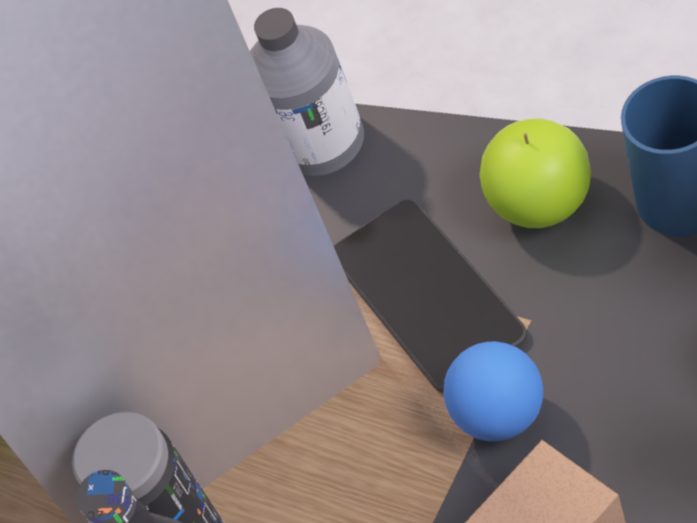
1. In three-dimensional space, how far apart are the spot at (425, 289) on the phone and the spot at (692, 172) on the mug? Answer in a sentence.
As the crow flies, the spot at (425, 289) on the phone to the spot at (692, 172) on the mug is 20.9 centimeters.
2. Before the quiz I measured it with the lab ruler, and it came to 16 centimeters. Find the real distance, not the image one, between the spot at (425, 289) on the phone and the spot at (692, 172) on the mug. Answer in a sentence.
A straight line from the spot at (425, 289) on the phone to the spot at (692, 172) on the mug would be 16 centimeters long.
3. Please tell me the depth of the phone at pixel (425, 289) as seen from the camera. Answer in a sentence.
The distance between the lens and the phone at pixel (425, 289) is 102.5 centimeters.
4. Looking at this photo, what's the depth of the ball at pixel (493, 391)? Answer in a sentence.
The ball at pixel (493, 391) has a depth from the camera of 93.2 centimeters.
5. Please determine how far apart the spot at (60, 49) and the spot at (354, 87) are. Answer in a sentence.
Between the spot at (60, 49) and the spot at (354, 87), the distance is 103.6 centimeters.
